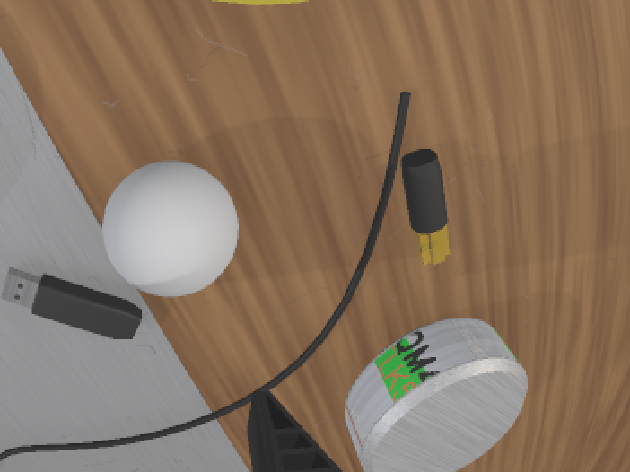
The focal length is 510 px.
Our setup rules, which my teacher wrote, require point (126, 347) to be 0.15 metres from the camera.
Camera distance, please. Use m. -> 0.185 metres
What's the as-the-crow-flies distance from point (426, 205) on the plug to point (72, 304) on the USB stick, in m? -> 0.127 metres
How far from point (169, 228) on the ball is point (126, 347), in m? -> 0.084 metres
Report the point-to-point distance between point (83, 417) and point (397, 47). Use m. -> 0.196 metres
